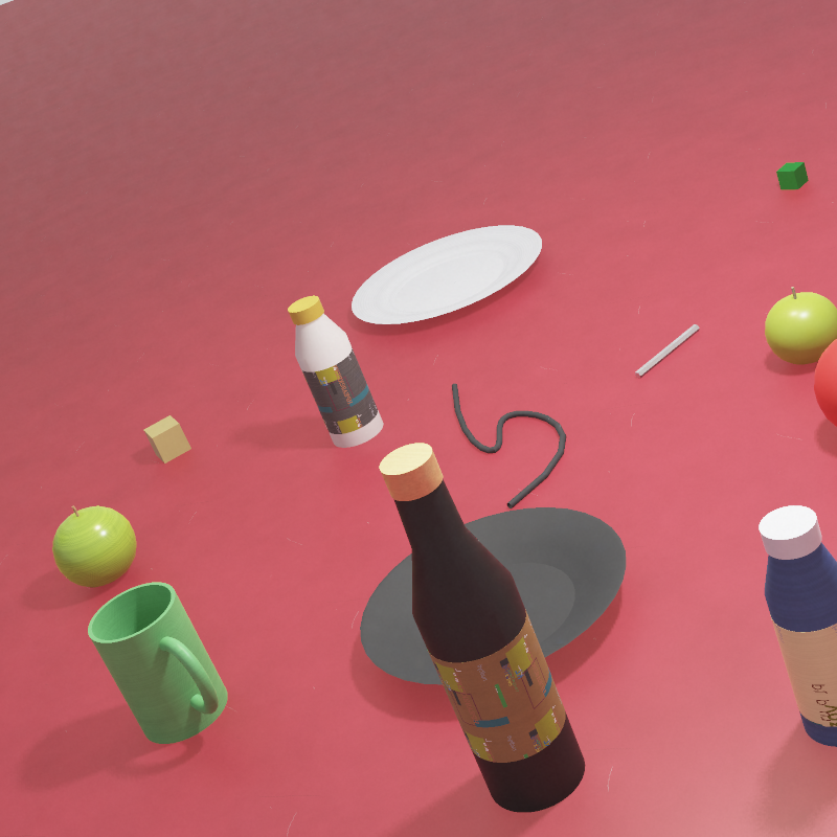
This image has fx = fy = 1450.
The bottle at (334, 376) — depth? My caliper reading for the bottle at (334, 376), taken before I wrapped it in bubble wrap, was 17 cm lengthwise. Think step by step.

Real size ≈ 17.0 cm (your figure)
Opposite edges: (301, 299), (362, 443)
Size in the image = √((362 − 301)² + (443 − 299)²) = 156 px
Distance from the camera = focal length × real size ÷ size in the image = 1450 × 17.0 ÷ 156 = 158.0 cm
